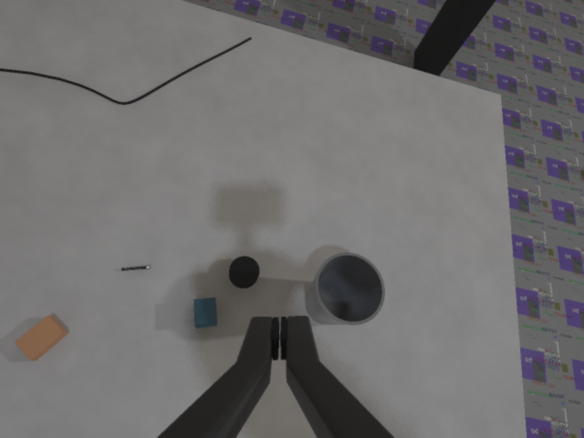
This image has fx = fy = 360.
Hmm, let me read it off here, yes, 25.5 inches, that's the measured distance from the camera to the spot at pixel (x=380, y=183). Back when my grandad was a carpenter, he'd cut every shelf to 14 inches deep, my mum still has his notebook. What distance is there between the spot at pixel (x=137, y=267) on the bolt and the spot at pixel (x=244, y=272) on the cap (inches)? ~5.9 inches
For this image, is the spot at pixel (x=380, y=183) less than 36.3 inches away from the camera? Yep
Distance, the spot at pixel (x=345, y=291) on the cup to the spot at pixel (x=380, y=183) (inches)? ~8.5 inches
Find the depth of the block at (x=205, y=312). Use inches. ~18.9 inches
